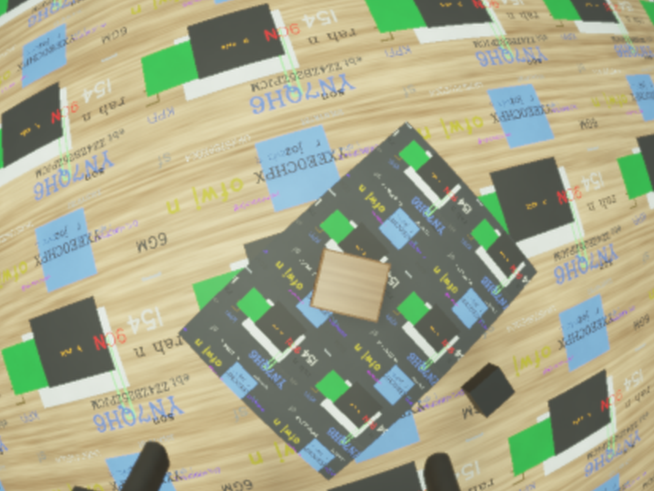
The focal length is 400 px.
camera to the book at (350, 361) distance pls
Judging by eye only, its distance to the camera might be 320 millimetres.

Looks like 252 millimetres.

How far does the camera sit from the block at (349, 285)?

Its depth is about 232 millimetres.

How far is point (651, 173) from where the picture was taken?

I'd say 298 millimetres.

